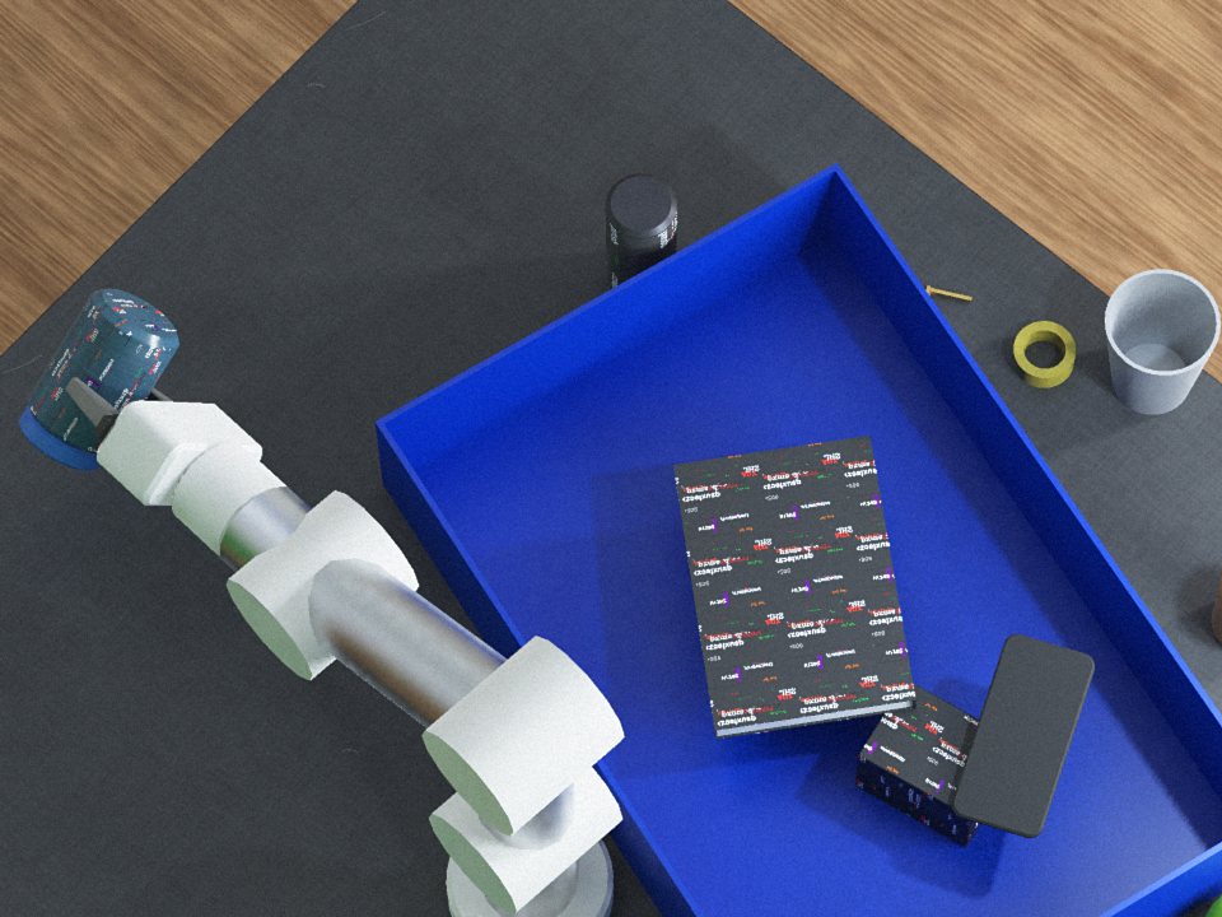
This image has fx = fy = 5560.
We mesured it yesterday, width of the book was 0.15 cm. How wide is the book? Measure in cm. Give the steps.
0.15 cm can't be right, so I'll go by the picture.
Distance from the camera ≈ 406.5 cm
Edges: (695, 602), (893, 571)
Size in pixels = sqrt((893 - 695)^2 + (602 - 571)^2) = 200 px
Physical size = distance from the camera * size in pixels / focal length = 406.5 * 200 / 5560 = 14.6 cm
